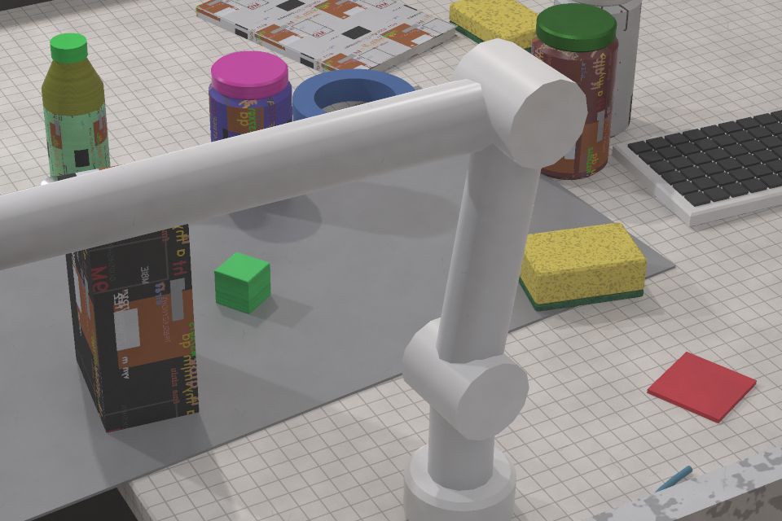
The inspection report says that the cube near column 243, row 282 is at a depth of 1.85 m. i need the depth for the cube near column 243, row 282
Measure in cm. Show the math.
Distance = 185.0 cm (as stated)
So the depth is 185.0 cm.
